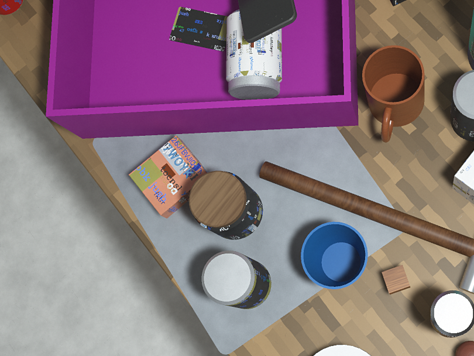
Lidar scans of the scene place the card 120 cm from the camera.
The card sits 120 cm from the camera.
